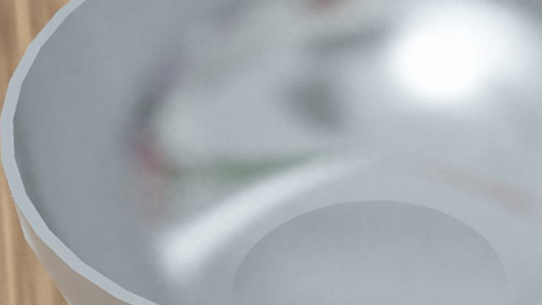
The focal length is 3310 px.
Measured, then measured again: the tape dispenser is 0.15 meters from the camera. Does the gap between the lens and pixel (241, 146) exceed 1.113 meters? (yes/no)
no
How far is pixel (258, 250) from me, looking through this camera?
Pixel (258, 250) sits about 0.794 meters away.
